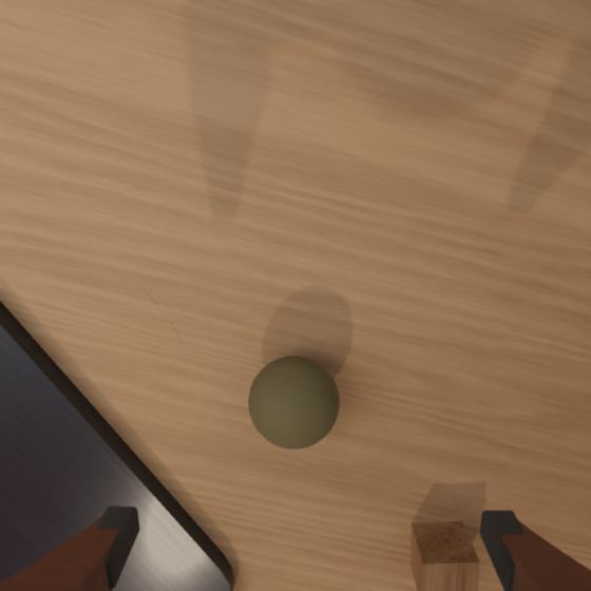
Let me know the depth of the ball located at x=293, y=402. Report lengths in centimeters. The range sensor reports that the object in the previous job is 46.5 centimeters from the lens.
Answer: 19.6
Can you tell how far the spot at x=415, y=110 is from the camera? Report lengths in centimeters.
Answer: 19.8
